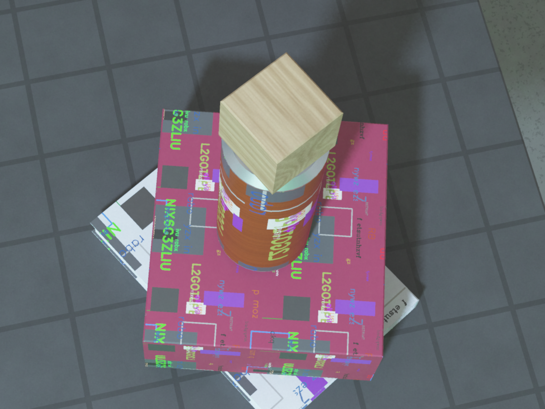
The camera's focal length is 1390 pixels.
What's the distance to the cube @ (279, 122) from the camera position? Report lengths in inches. 24.9
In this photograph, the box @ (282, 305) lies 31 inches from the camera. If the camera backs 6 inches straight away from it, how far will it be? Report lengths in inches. 37
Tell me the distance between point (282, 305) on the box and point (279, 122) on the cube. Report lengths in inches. 7
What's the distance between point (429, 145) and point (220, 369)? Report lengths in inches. 8.2
